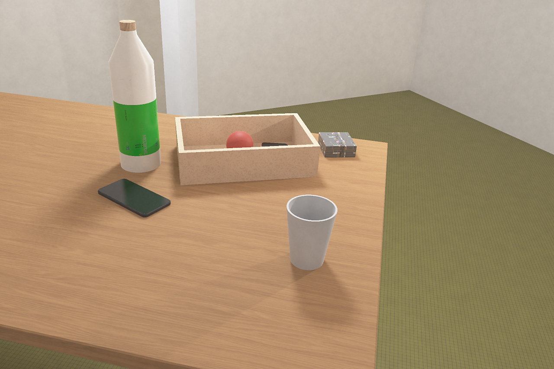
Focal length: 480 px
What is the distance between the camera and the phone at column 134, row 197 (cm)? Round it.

about 95 cm

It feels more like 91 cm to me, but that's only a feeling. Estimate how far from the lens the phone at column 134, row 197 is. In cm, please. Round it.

about 95 cm

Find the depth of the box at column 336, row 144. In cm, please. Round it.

about 116 cm

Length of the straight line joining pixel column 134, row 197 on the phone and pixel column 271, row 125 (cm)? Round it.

about 41 cm

